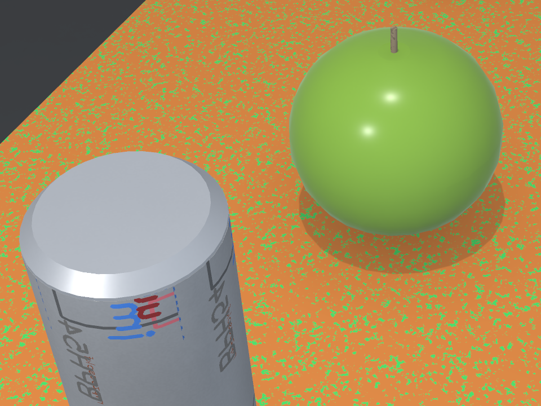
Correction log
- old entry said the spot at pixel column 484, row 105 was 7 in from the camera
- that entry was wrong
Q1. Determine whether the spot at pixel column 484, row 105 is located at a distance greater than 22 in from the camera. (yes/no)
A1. no

